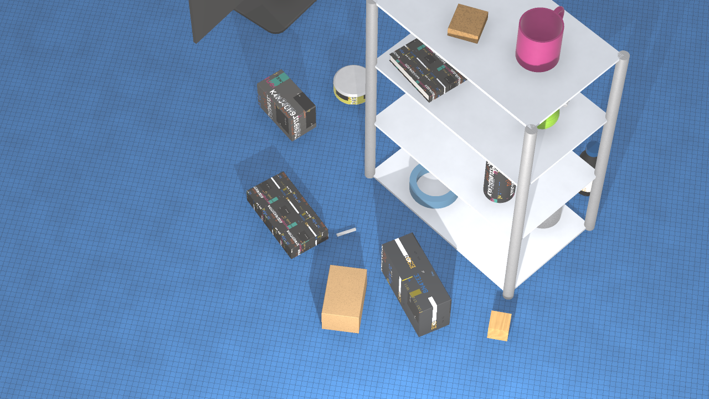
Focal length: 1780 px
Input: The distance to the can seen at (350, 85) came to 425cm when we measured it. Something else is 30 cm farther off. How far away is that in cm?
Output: 455 cm.
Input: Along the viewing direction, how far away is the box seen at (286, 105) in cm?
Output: 416 cm.
